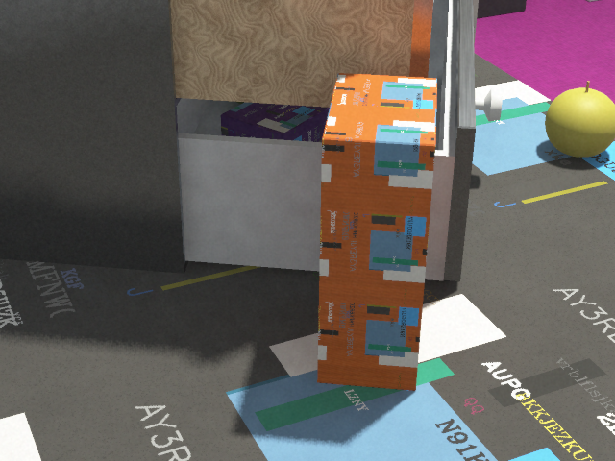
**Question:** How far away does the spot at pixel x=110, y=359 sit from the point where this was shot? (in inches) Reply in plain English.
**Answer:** 27.2 inches.

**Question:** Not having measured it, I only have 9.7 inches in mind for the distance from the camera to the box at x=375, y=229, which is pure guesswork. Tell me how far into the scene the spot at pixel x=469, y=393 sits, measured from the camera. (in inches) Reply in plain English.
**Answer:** 26.2 inches or so.

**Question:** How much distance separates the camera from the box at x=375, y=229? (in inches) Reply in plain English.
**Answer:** That's 23.9 inches.

